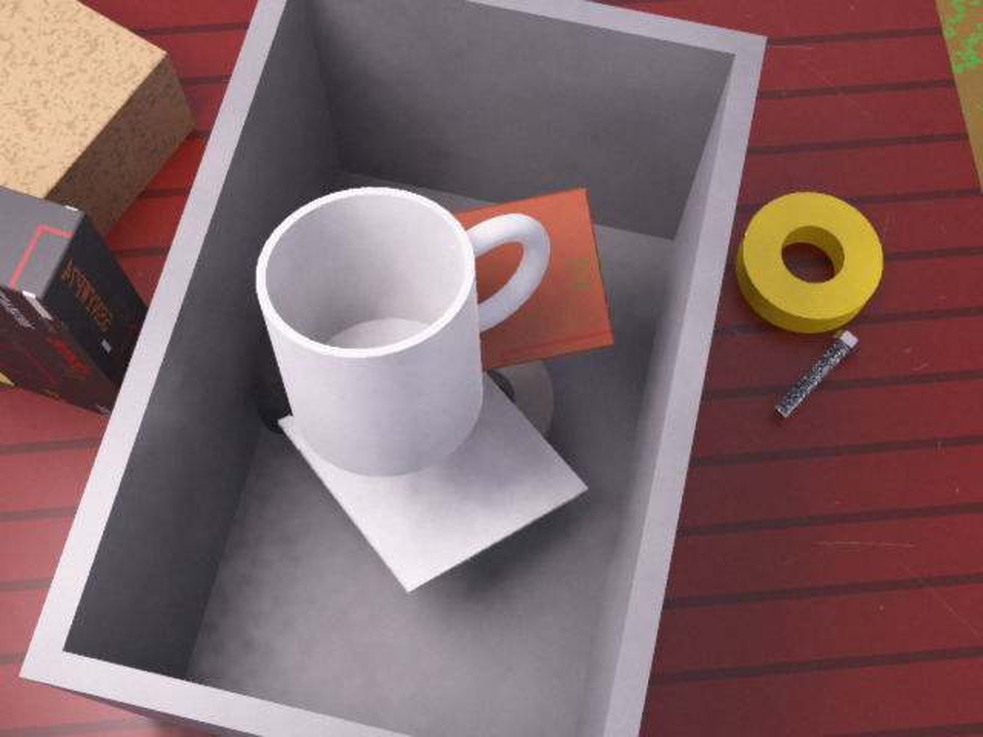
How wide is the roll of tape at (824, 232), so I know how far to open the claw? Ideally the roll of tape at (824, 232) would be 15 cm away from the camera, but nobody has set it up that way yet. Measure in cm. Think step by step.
Distance from the camera: about 62.6 cm
Edge pixels: (747, 232), (871, 294)
Size in pixels = sqrt((871 - 747)^2 + (294 - 232)^2) = 139 px
Focal length: about 1250 px
True size = distance from the camera * size in pixels / focal length = 62.6 * 139 / 1250 = 7.0 cm
